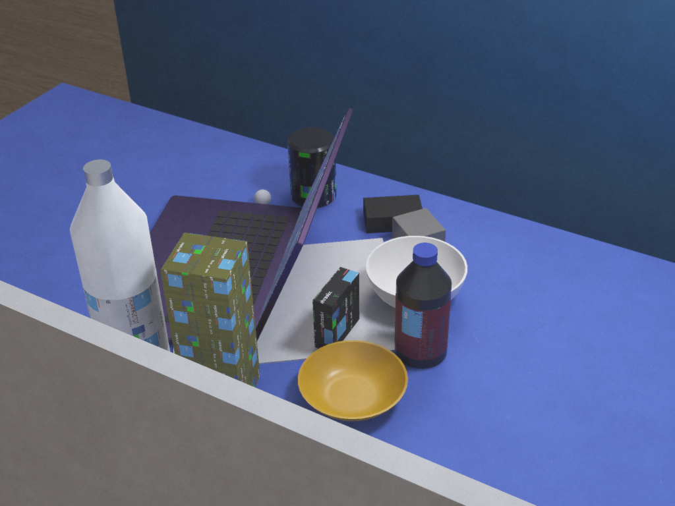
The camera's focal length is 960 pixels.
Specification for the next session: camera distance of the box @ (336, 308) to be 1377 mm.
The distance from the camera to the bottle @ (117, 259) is 1086 mm.
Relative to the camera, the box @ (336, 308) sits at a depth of 1226 mm.
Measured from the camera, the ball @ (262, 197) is 1517 mm away.
